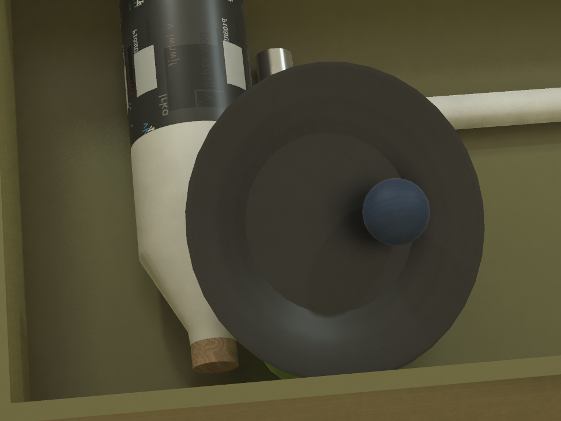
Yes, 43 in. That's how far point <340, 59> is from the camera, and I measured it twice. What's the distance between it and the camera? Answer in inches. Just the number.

43

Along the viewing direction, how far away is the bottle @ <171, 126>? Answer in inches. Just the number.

38.1

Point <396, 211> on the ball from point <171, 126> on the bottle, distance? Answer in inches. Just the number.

6.6

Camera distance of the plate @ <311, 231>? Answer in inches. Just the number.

36.7

